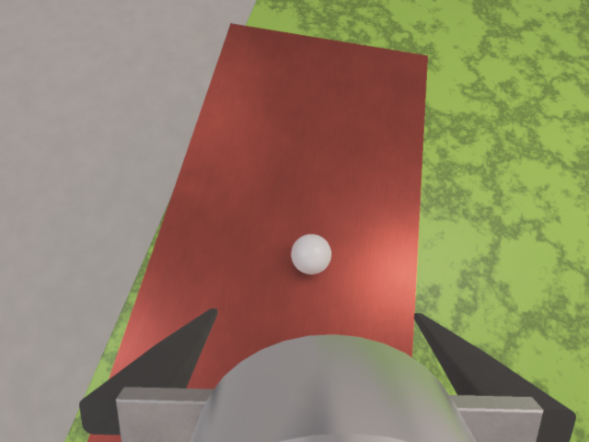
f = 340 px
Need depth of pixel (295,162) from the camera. 42.6 cm.
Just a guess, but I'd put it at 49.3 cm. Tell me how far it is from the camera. 42.6 cm.
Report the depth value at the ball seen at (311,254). 34.1 cm.
